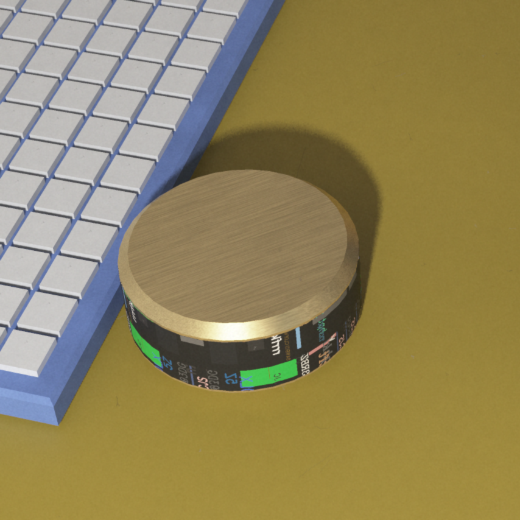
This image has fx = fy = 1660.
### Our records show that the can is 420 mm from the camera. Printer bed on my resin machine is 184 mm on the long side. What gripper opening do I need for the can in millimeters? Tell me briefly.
61 mm wide.

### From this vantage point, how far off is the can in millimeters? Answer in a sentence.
No need to estimate: it's 420 mm.

